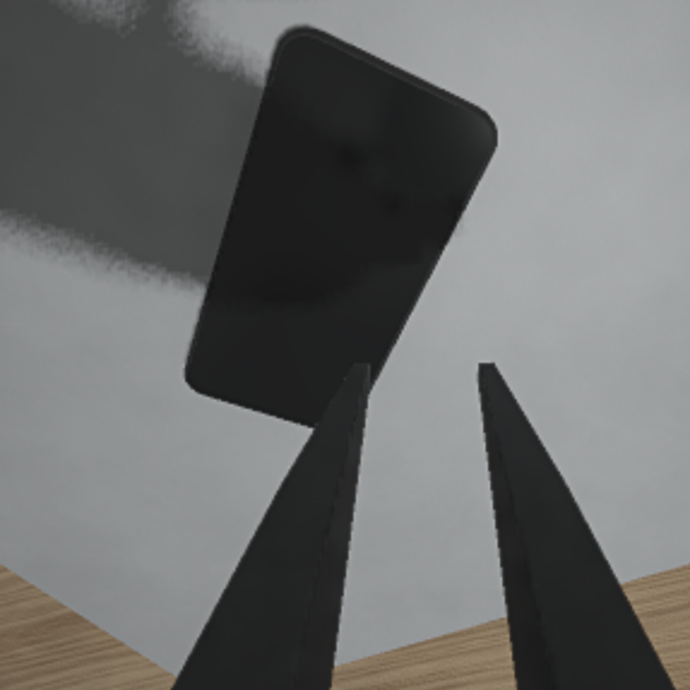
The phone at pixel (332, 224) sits 15.3 cm from the camera.
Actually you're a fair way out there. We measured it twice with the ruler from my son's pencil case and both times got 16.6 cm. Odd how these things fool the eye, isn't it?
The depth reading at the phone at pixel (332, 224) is 16.6 cm.
